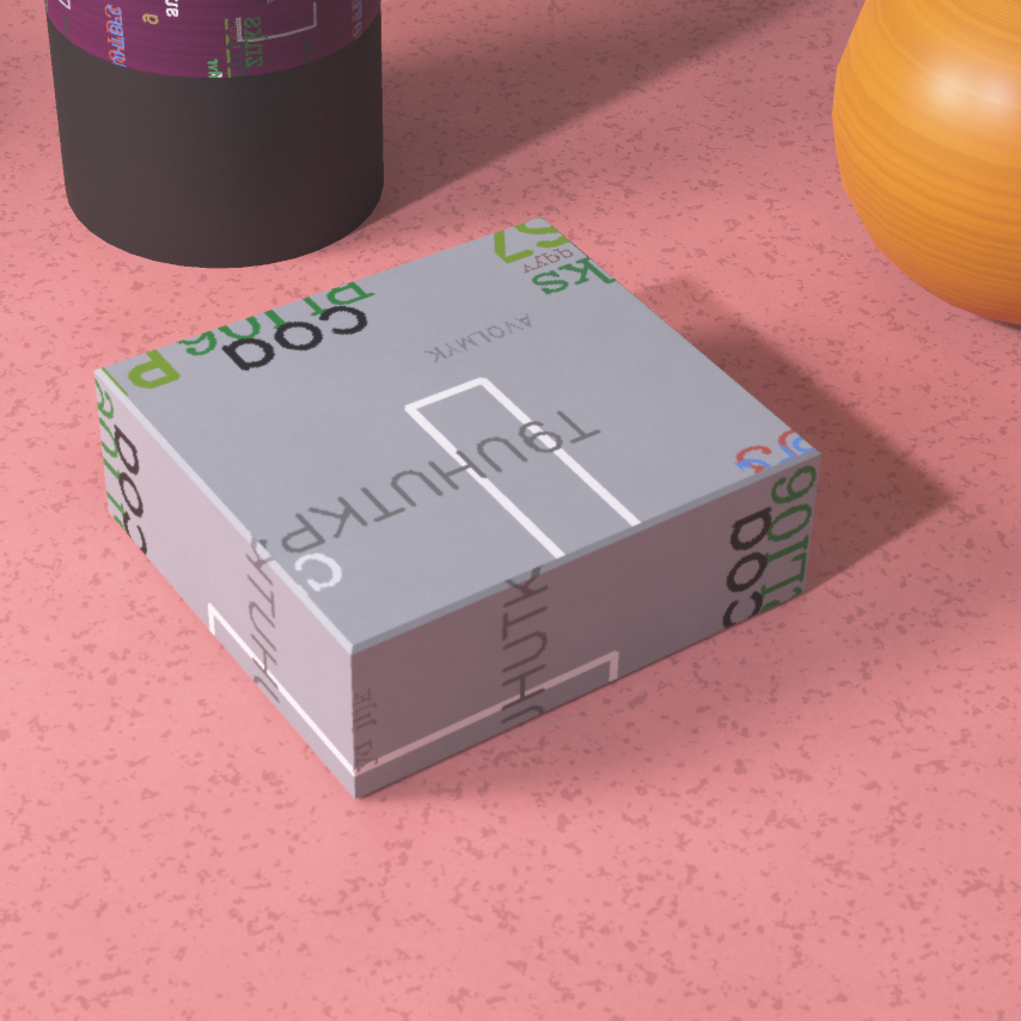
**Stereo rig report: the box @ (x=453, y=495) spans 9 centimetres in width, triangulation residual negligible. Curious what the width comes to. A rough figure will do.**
9 centimetres

